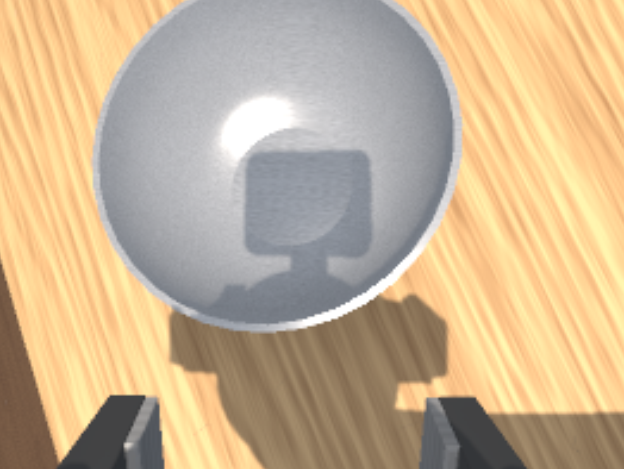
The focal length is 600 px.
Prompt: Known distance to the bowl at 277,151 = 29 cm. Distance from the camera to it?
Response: The stated value is 29 cm.

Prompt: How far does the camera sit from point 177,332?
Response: The camera is 28 cm from point 177,332.

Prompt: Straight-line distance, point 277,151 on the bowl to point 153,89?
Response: It comes to 6 cm.

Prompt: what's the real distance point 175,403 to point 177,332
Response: Straight line: 3 cm.

